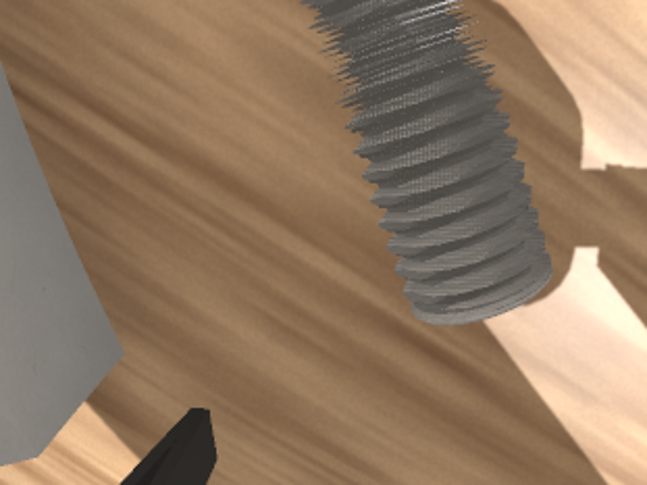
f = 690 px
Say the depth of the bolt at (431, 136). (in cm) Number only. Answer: 7.7
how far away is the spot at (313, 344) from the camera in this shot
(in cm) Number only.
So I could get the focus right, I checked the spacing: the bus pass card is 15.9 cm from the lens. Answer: 12.1
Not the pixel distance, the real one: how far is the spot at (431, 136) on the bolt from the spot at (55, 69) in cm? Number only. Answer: 7.2
